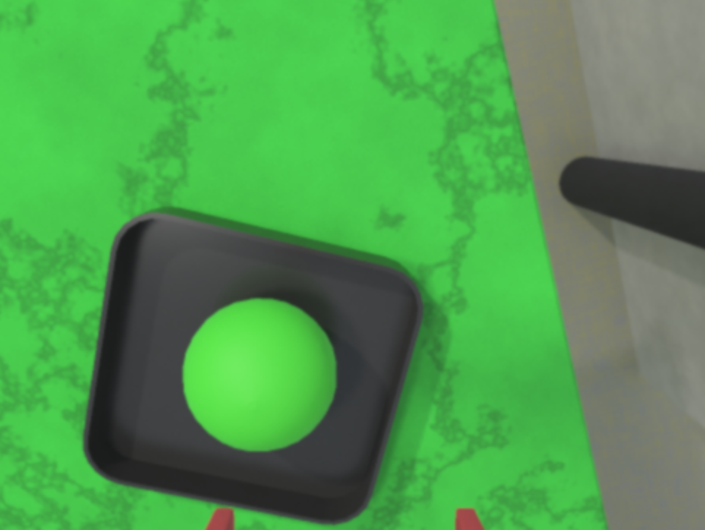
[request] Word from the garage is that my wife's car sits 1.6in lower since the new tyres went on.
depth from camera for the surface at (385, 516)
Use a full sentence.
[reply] The depth of the surface at (385, 516) is 13.5in.
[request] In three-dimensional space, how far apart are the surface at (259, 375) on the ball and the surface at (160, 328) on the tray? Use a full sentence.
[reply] The 3D distance between the surface at (259, 375) on the ball and the surface at (160, 328) on the tray comes to 3.3in.
